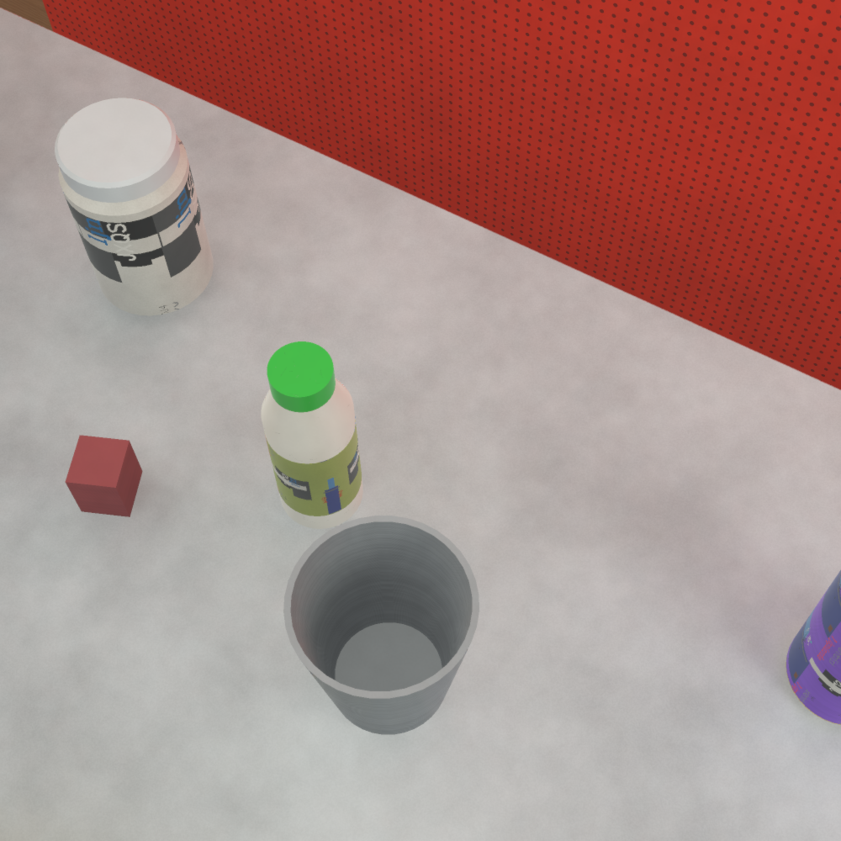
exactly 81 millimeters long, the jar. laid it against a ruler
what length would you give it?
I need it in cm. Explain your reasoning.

Real size = 8.1 cm (your figure)
There's nothing to calculate: the length is 8.1 cm.
